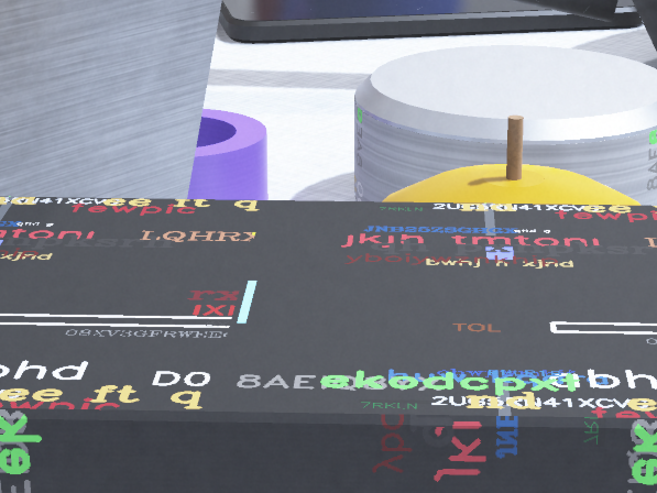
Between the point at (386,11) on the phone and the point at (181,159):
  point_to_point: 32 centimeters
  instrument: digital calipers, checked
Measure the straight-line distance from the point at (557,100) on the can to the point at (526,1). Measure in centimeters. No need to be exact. 15 centimeters
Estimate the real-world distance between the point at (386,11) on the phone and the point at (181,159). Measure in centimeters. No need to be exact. 32 centimeters
